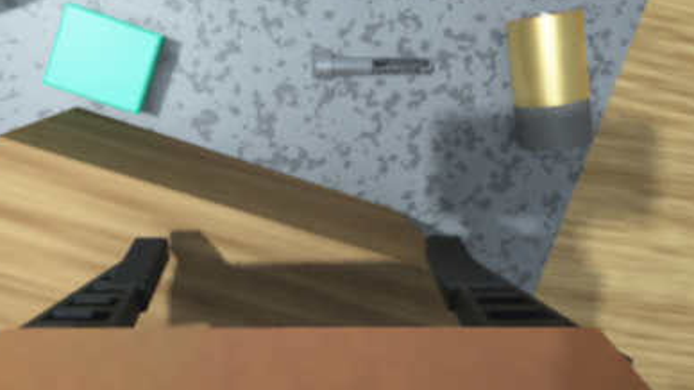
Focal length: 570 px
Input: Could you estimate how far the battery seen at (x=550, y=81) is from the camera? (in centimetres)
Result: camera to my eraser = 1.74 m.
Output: 26.3
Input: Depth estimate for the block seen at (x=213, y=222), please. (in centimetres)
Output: 18
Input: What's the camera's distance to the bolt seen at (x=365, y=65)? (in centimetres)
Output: 26.5
